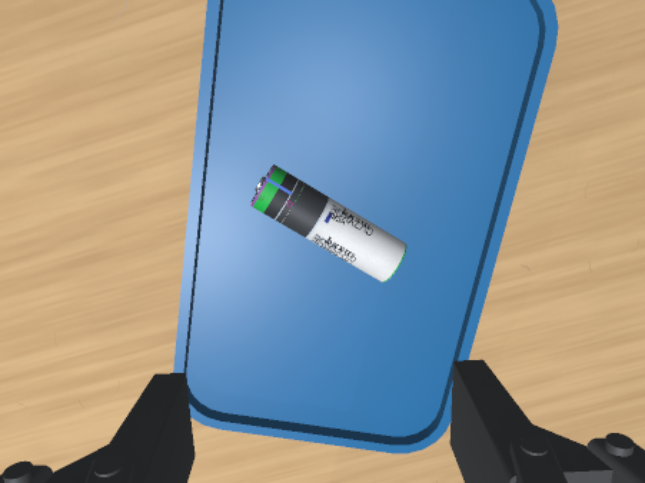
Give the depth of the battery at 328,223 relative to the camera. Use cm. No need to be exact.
About 24cm.
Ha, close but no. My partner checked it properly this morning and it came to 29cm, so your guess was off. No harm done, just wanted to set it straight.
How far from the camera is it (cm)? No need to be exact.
The depth is 29cm.
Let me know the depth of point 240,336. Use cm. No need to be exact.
That's 34cm.
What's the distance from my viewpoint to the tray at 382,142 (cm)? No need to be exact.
Depth: 30cm.
